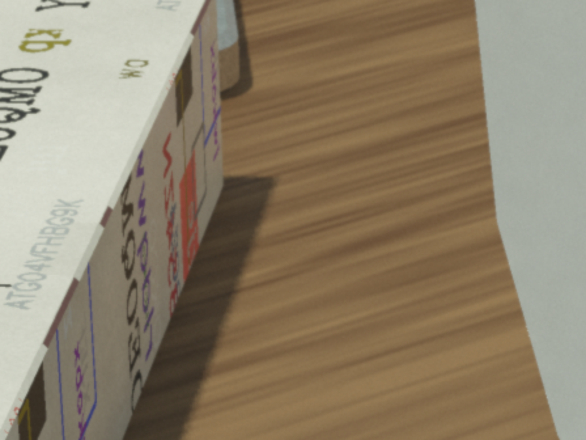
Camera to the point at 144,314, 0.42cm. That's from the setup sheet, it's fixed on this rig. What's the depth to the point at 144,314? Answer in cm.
About 47.9cm, going by the photo. Is 0.42cm a typo?

